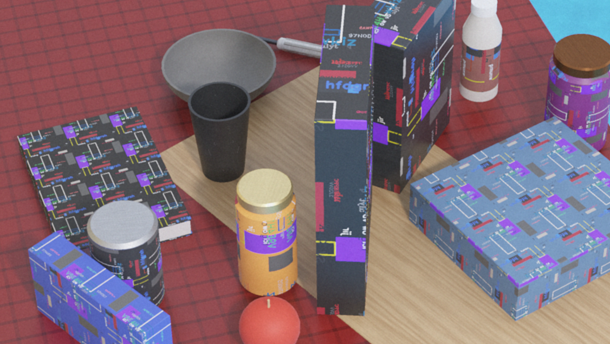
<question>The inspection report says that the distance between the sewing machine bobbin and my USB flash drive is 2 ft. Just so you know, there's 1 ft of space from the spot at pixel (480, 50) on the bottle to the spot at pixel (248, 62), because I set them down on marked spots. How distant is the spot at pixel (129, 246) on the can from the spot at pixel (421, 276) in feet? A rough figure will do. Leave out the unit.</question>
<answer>1</answer>
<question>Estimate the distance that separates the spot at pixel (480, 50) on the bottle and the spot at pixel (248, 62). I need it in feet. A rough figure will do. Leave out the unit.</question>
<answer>1</answer>
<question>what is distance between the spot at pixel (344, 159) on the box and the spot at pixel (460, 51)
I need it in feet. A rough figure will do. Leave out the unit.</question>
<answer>2</answer>
